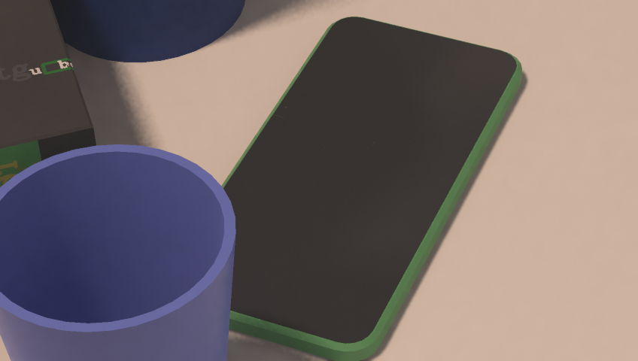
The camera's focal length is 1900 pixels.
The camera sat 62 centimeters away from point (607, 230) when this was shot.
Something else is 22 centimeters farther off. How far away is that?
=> 84 centimeters
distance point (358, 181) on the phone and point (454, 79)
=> 6.2 centimeters
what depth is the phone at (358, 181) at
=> 62.9 centimeters
